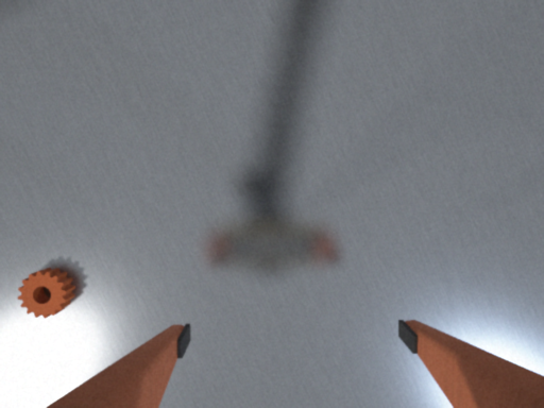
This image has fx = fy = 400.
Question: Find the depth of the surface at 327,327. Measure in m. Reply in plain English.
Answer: Depth: 0.228 metres.

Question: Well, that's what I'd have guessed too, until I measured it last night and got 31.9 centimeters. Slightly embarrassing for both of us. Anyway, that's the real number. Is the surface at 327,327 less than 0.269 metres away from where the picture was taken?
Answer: No.

